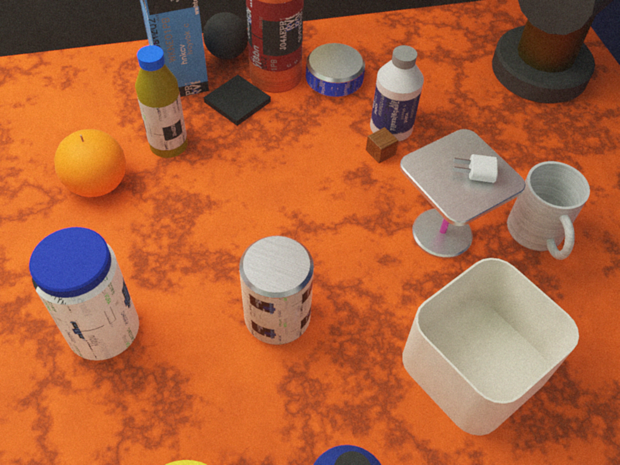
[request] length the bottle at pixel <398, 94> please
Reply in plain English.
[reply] The overall length of the bottle at pixel <398, 94> works out to 116mm.
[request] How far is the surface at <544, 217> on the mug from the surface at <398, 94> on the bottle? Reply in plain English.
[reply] A straight line from the surface at <544, 217> on the mug to the surface at <398, 94> on the bottle would be 236mm long.
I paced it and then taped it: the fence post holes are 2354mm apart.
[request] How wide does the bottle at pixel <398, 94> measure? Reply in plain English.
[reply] Width-wise, the bottle at pixel <398, 94> comes in at 58mm.
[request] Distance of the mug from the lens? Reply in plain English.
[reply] The mug sits 754mm from the camera.
